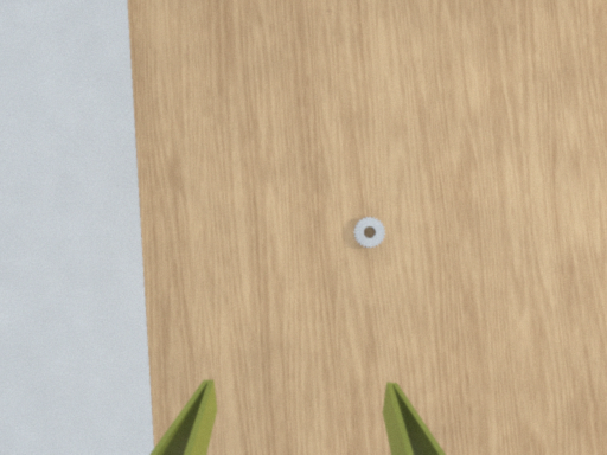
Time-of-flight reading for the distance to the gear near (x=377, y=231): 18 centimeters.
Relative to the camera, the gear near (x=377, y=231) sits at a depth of 18 centimeters.
